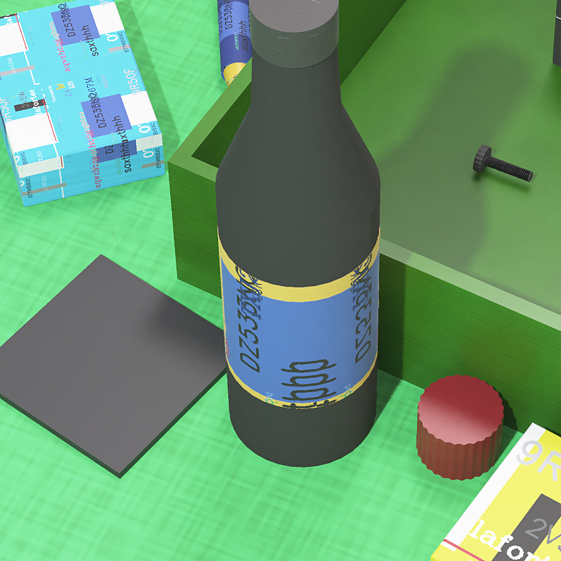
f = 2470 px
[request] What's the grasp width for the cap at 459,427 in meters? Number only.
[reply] 0.033
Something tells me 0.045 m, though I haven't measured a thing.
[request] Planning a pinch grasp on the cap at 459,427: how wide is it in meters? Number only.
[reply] 0.033
